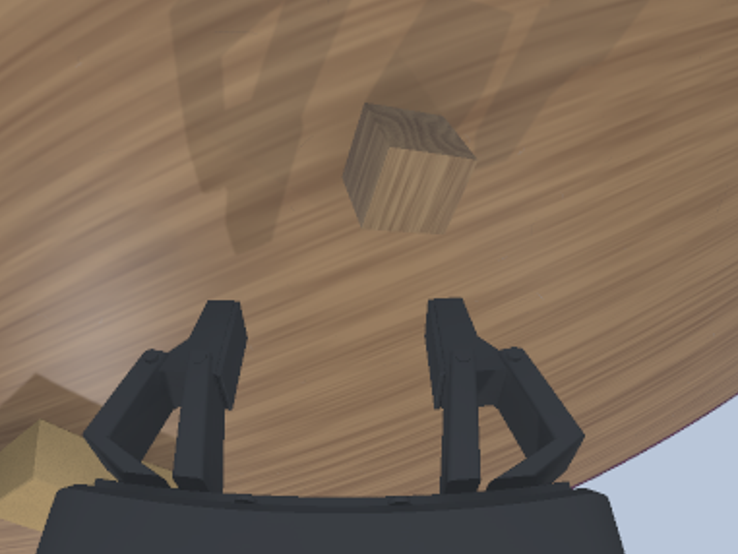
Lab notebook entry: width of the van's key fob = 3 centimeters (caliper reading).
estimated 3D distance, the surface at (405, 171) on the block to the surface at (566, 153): 8.1 centimeters
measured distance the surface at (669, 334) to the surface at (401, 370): 20.9 centimeters
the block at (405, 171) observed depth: 13.2 centimeters
